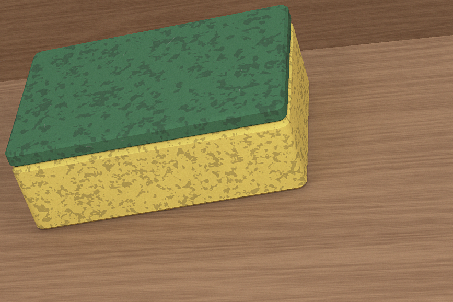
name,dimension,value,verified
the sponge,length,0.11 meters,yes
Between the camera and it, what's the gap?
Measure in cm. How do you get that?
Physical size = 11.0 cm, as given
Opposite edges: (6, 149), (308, 93)
Size in the image = √((308 − 6)² + (149 − 93)²) = 307 px
Focal length ≈ 1420 px
Distance from the camera = focal length × physical size / size in the image = 1420 × 11.0 / 307 = 50.9 cm
